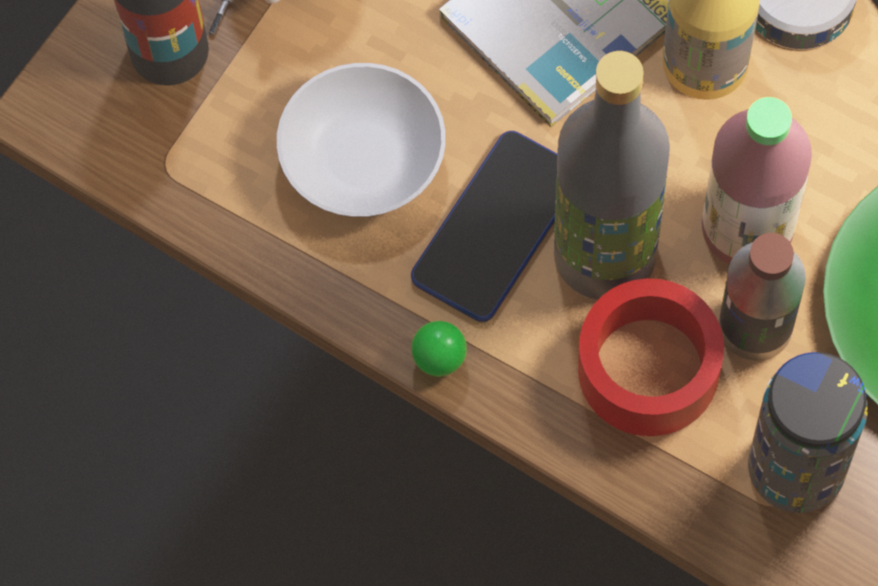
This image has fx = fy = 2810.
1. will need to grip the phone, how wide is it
roughly 0.07 metres
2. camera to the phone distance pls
I'd estimate 2.07 metres.
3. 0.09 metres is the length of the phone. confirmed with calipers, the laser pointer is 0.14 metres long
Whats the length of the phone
It's 0.09 metres long.
